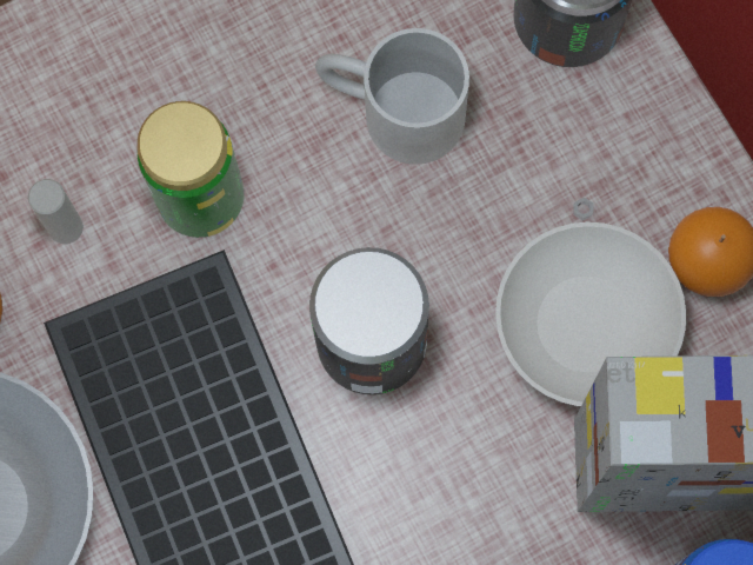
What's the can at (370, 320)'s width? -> about 7.2 centimetres
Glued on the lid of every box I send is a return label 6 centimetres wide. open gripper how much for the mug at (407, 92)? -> about 7.9 centimetres
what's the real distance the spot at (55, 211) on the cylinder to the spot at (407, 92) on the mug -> about 26 centimetres
